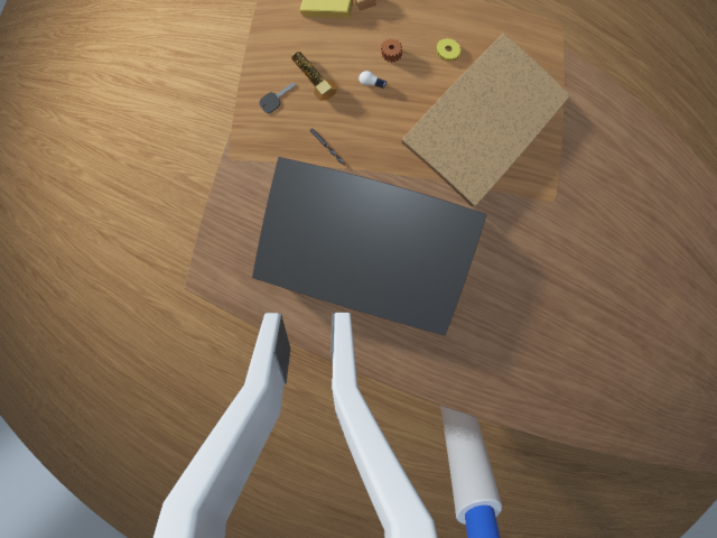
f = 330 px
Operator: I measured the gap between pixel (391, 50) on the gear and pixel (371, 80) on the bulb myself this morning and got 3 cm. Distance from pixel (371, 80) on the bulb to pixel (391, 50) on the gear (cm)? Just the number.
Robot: 3
